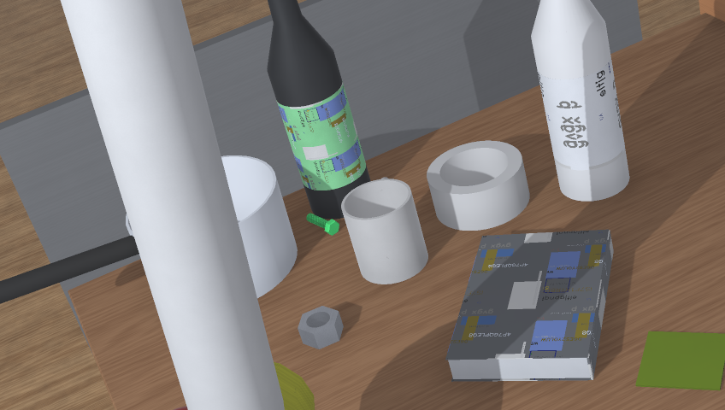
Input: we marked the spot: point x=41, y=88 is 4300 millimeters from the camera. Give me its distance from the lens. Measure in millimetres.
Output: That's given as 4300 millimeters.
